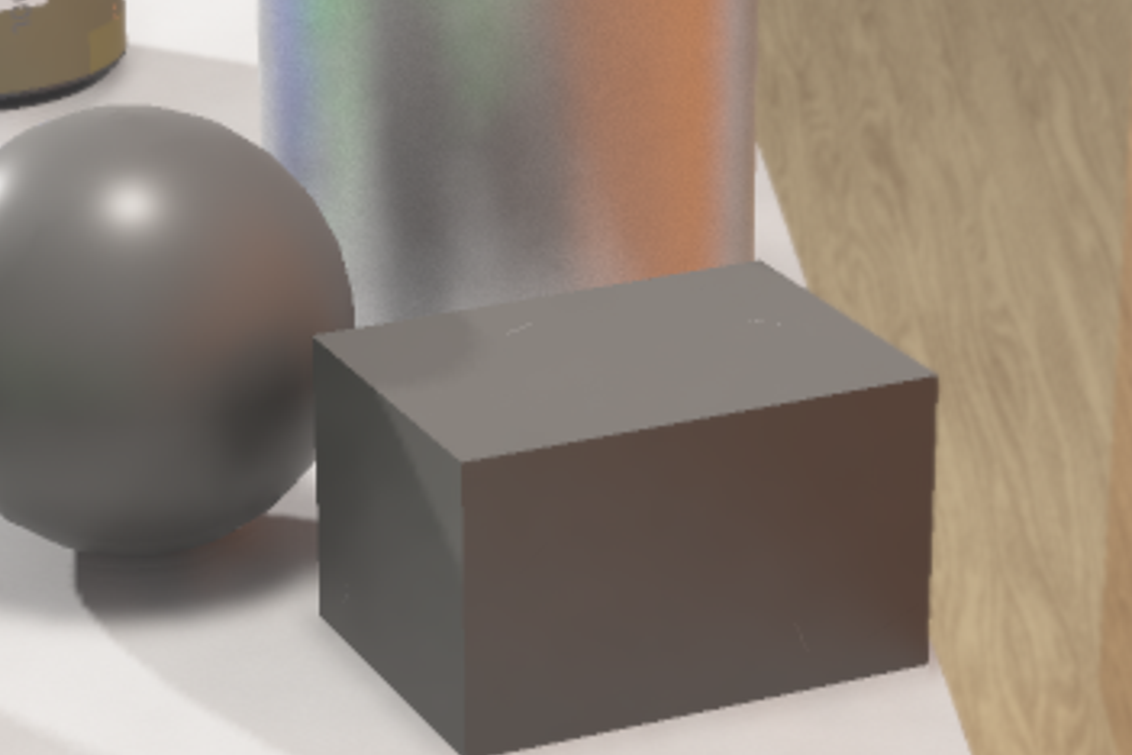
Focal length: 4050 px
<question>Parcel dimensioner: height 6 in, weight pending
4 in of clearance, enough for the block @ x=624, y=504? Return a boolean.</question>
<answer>True</answer>
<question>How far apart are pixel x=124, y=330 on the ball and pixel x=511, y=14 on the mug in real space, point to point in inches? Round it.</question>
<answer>Roughly 4 in.</answer>
